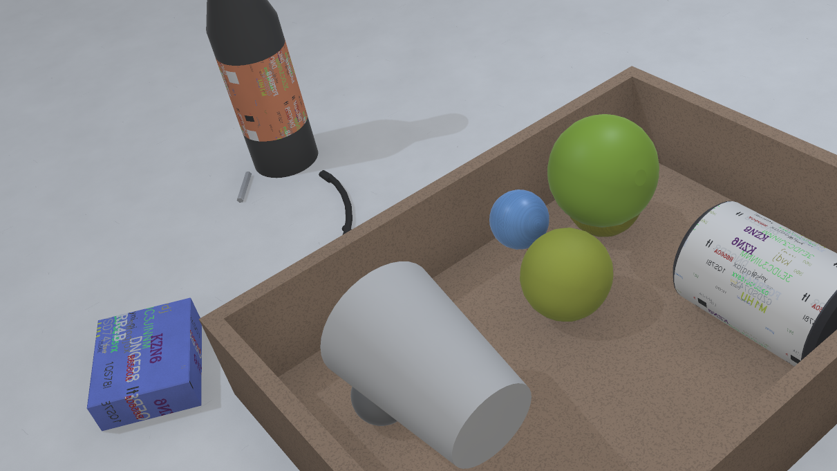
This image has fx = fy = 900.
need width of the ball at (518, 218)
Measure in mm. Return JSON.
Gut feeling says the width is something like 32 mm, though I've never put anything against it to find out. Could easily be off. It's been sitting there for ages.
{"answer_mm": 42}
